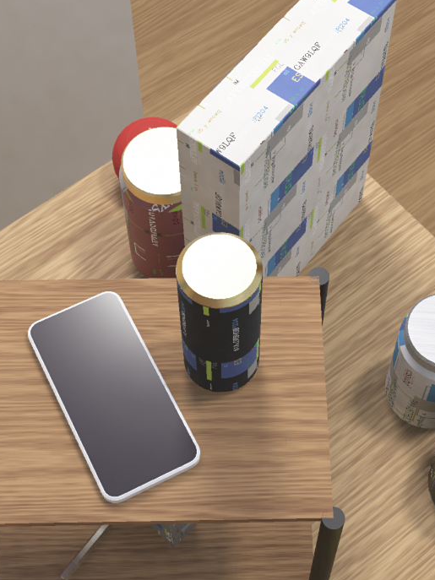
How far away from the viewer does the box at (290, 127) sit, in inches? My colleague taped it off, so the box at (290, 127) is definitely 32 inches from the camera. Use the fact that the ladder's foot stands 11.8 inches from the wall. 32 inches from the camera.
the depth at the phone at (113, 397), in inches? It's 30.1 inches away.
